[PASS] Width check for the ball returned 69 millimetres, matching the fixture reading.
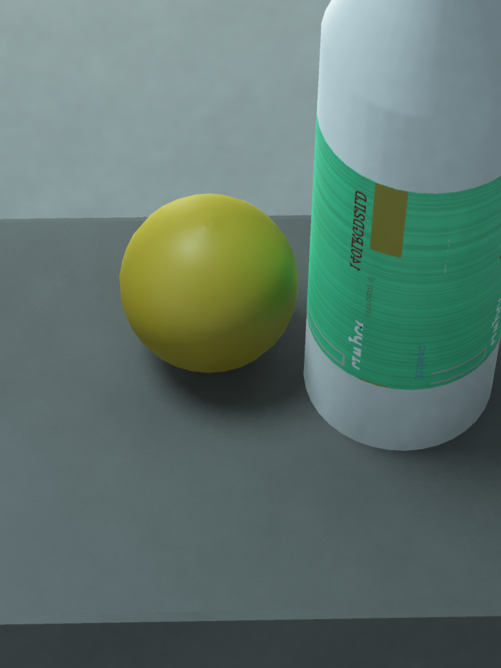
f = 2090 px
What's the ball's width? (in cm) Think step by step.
Physical span ≈ 6.9 cm (given)
There's nothing to calculate: the width is 6.9 cm.
